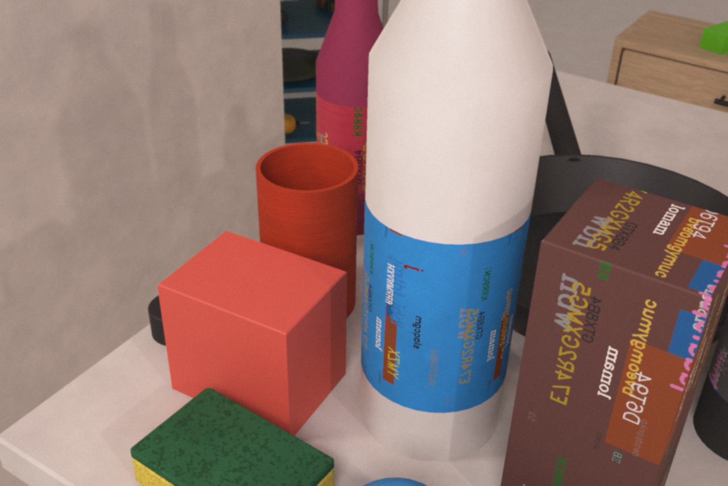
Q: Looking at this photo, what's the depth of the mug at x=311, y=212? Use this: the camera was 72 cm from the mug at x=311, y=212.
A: 72 cm.
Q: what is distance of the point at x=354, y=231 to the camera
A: About 77 cm.
